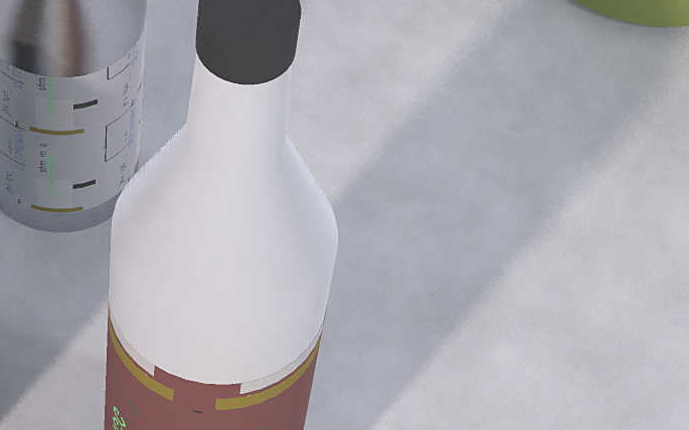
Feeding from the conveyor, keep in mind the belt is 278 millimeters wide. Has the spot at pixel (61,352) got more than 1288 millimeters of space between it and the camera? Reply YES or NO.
NO
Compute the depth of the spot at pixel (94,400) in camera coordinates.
896 millimeters
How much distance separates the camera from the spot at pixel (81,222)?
939 millimeters
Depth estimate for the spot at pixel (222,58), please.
630 millimeters
